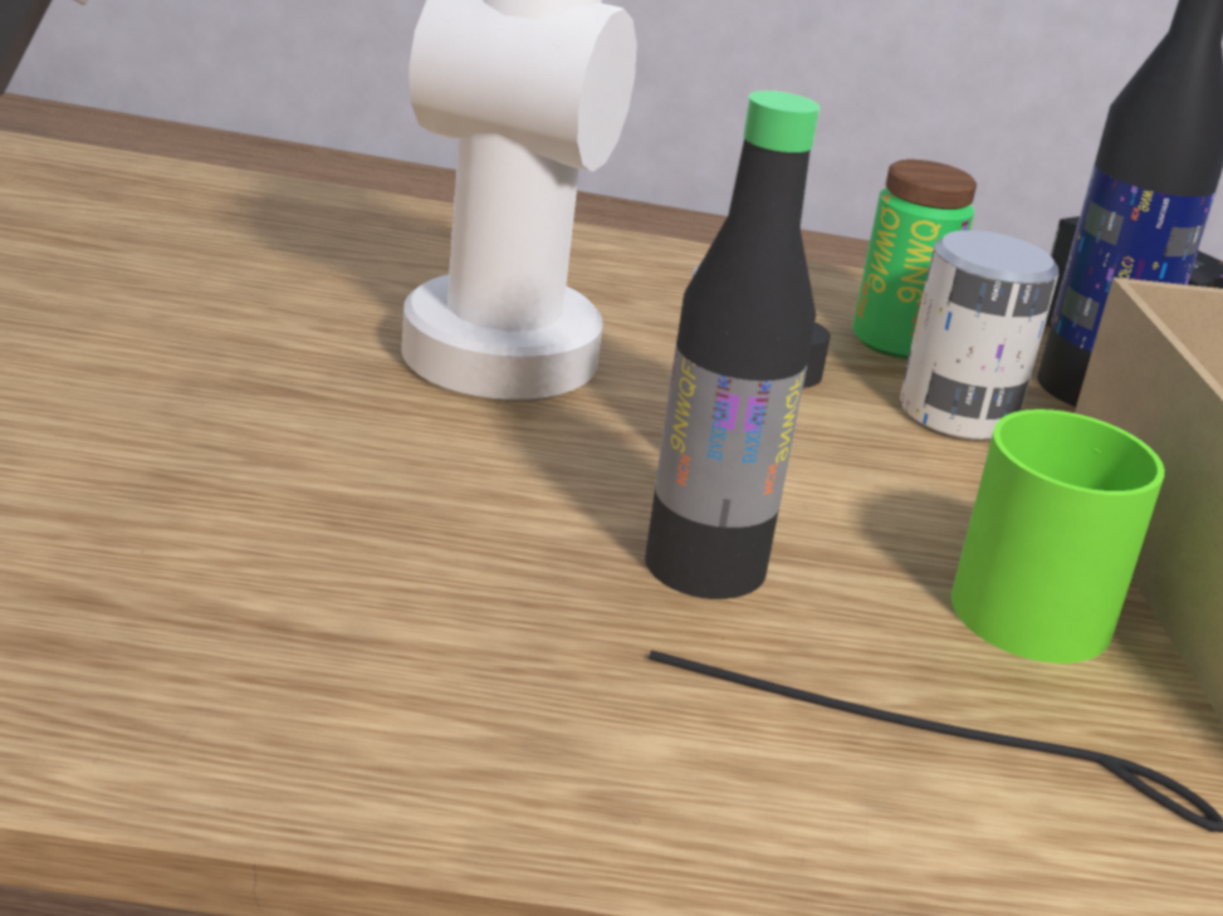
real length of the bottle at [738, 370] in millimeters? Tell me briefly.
About 235mm.
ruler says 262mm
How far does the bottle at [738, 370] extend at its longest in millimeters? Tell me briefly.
262mm end to end.
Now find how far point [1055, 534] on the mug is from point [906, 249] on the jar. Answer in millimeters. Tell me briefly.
I get 358mm.
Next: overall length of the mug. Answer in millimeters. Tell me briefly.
135mm.
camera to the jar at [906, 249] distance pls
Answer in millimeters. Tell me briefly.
The camera is 1037mm from the jar at [906, 249].
